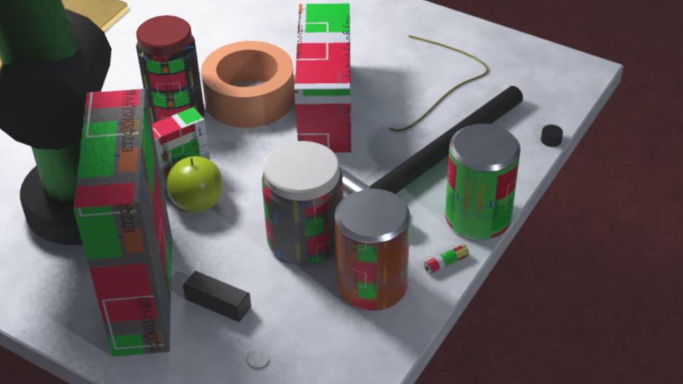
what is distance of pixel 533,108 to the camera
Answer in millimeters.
1341
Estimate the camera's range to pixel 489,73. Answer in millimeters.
1393
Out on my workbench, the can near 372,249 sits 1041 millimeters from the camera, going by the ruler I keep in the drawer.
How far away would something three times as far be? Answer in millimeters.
3123
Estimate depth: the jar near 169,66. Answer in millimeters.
1241
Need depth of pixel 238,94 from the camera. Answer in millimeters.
1292
